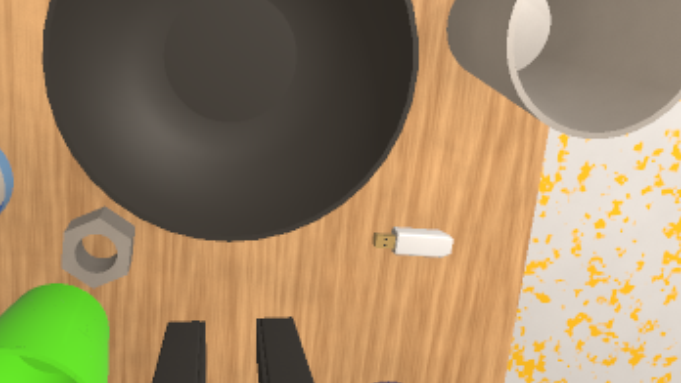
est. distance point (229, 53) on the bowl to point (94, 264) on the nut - 15 cm
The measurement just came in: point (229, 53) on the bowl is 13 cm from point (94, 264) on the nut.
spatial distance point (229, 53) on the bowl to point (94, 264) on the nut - 13 cm
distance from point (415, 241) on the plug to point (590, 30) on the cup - 13.2 cm
